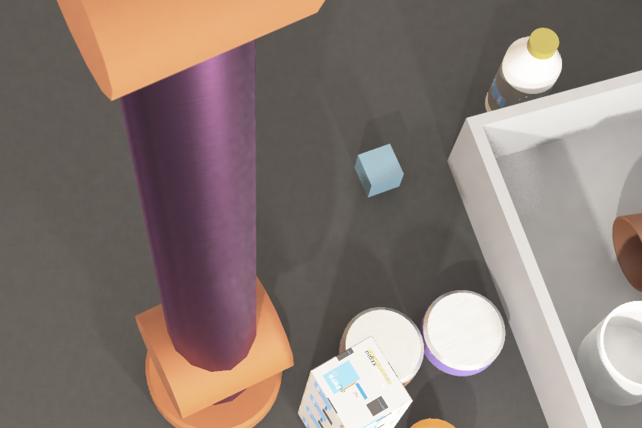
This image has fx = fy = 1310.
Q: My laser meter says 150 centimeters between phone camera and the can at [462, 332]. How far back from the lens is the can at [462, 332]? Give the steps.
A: Depth = 150.0 cm, as given
Answer: 150.0 cm
